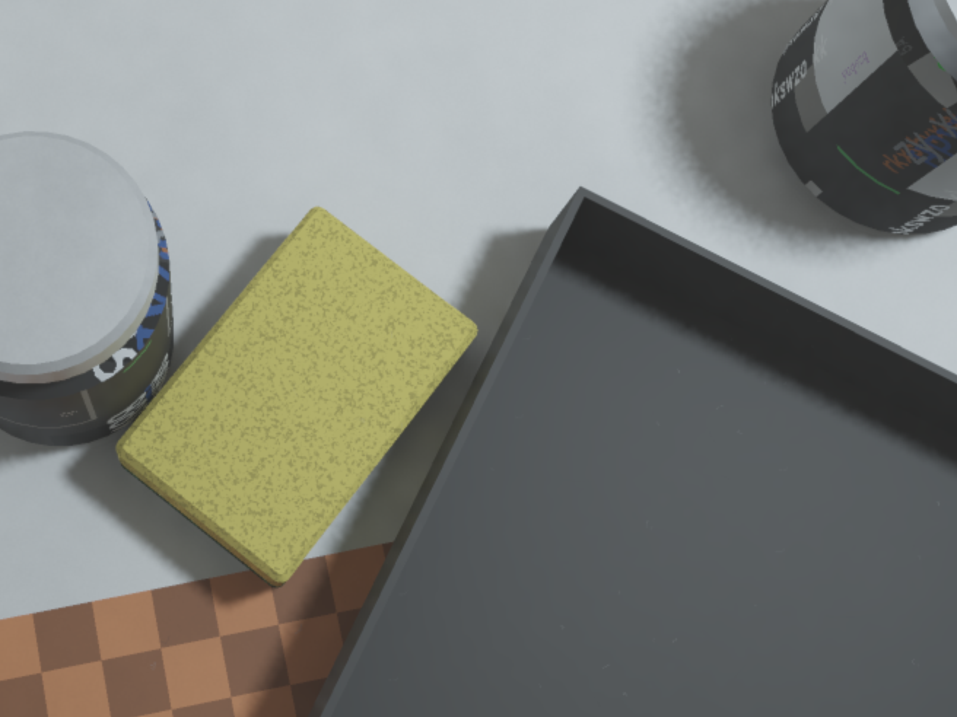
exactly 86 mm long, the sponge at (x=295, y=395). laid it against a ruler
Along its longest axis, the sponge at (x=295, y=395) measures 86 mm.
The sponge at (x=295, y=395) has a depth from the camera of 391 mm.
